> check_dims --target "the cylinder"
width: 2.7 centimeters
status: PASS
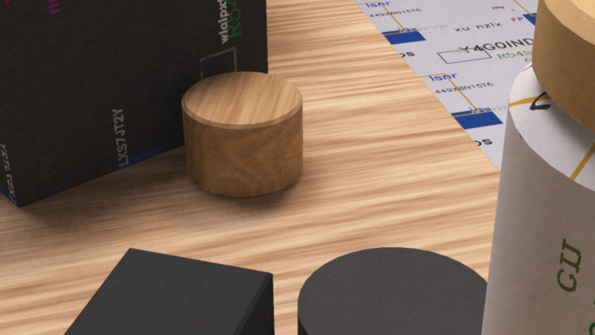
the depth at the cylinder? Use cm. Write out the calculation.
Real size ≈ 2.7 cm (given)
Edge pixels: (184, 138), (302, 130)
Size in the image = √((302 - 184)² + (138 - 130)²) = 118 px
Focal length ≈ 1100 px
Depth = focal length × real size / size in the image = 1100 × 2.7 / 118 = 25.2 cm
